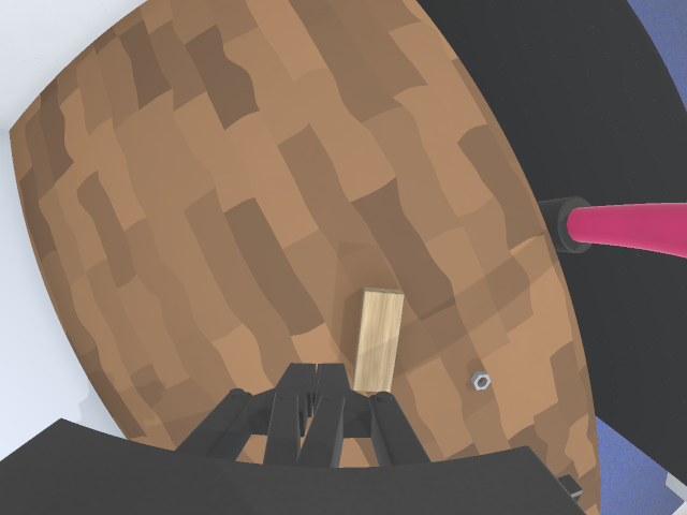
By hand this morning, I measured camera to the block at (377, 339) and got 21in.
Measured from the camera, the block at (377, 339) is 21in away.
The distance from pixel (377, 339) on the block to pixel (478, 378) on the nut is 9in.
